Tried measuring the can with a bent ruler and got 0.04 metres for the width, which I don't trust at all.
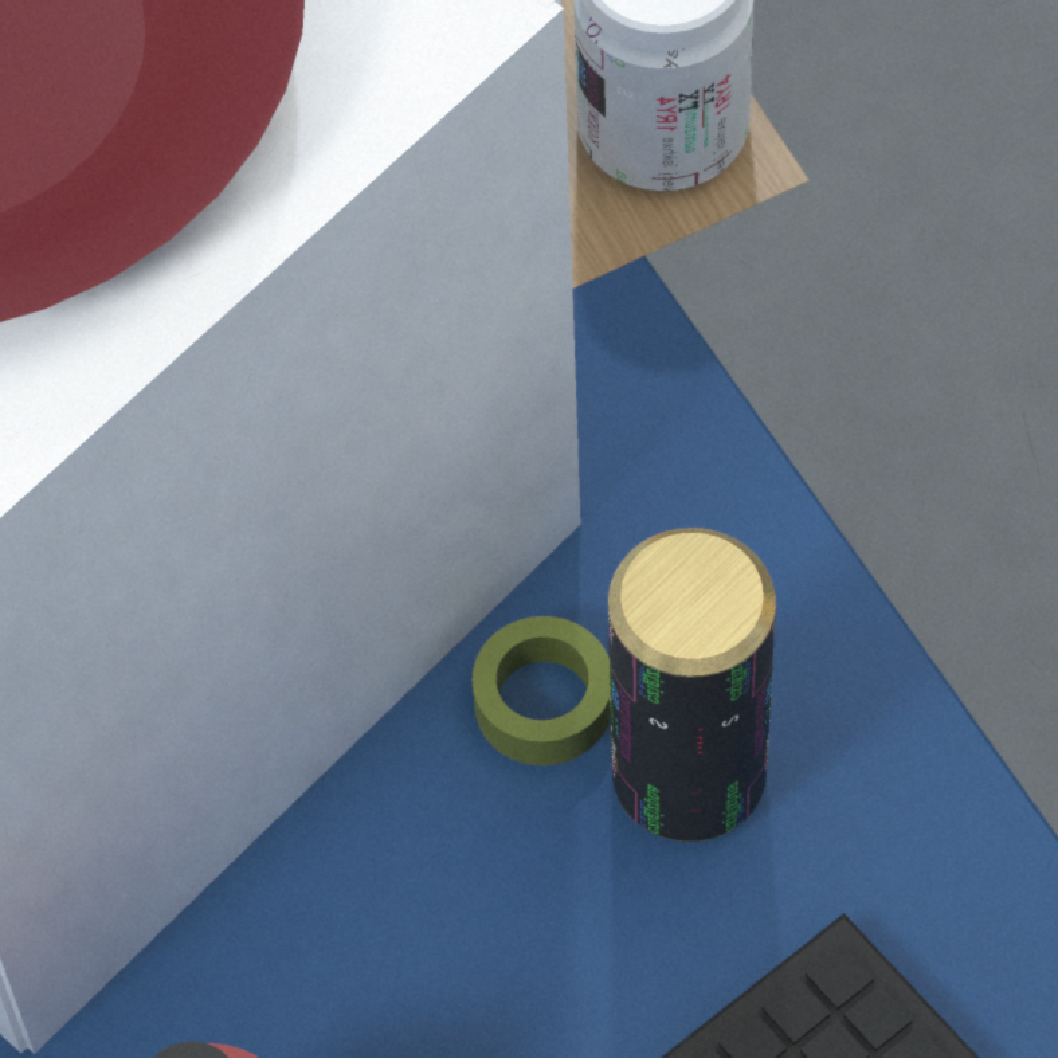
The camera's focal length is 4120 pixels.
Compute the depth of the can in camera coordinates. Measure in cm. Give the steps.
True size: about 5.2 cm
Edges: (610, 684), (771, 684)
Size in the image = 771 - 610 = 161 px
Distance from the camera = focal length * true size / size in the image = 4120 * 5.2 / 161 = 133.1 cm
